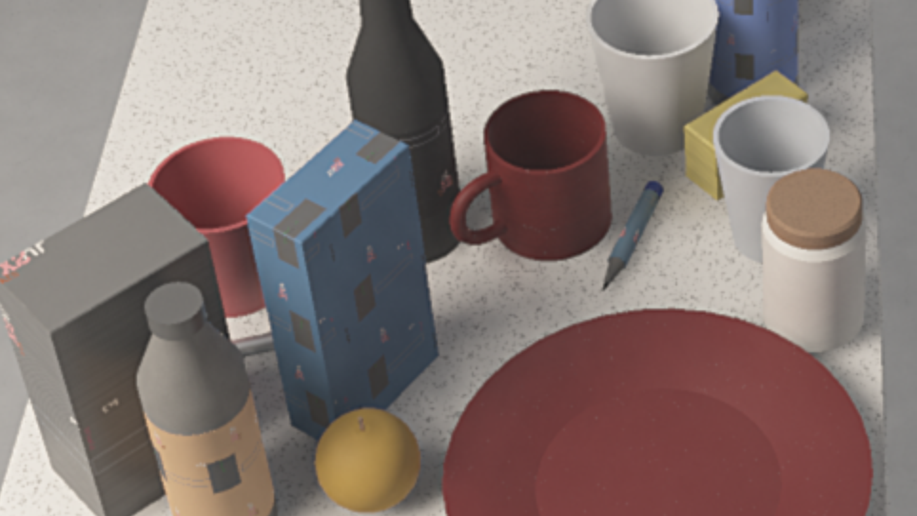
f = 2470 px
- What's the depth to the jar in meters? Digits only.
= 1.45
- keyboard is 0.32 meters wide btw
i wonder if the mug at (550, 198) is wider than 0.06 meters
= yes
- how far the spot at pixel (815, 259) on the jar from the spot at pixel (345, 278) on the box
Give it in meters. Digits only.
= 0.27
